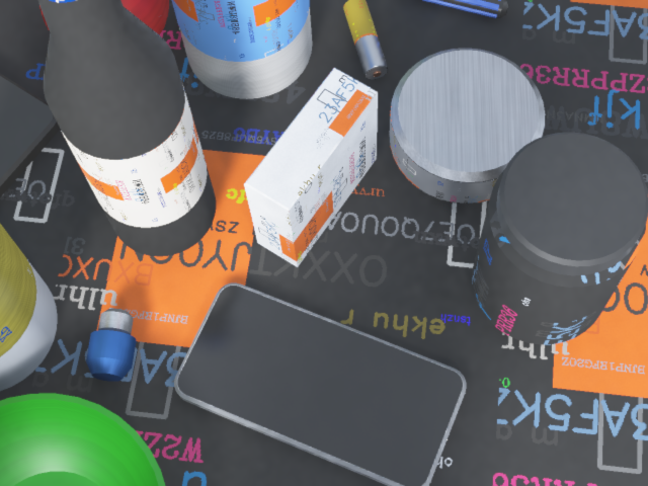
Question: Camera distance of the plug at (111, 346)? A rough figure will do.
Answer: 0.55 m

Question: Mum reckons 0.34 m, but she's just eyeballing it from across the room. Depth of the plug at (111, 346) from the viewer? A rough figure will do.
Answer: 0.55 m

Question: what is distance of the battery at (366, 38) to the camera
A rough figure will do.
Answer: 0.63 m

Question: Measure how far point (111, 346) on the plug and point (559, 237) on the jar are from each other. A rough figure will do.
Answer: 0.23 m

